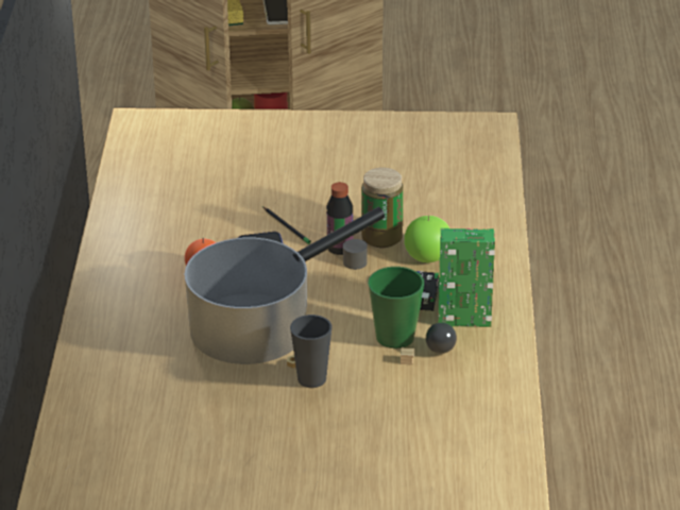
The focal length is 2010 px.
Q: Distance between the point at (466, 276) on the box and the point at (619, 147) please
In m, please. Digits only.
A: 2.06
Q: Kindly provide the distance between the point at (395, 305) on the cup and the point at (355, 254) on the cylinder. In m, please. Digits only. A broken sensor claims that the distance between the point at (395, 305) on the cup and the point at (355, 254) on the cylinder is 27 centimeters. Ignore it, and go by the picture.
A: 0.25
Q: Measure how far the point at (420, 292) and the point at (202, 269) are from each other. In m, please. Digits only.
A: 0.38
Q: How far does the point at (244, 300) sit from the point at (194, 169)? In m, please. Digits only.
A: 0.43
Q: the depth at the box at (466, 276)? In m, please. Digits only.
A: 3.28
